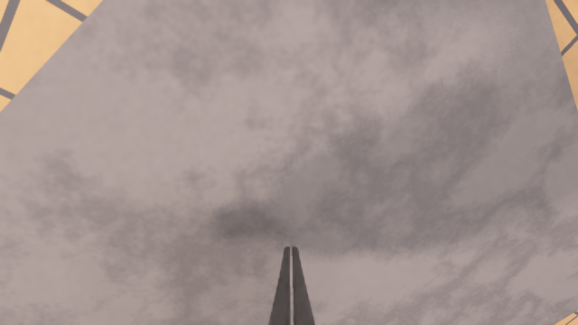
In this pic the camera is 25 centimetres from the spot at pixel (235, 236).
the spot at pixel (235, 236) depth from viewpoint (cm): 25
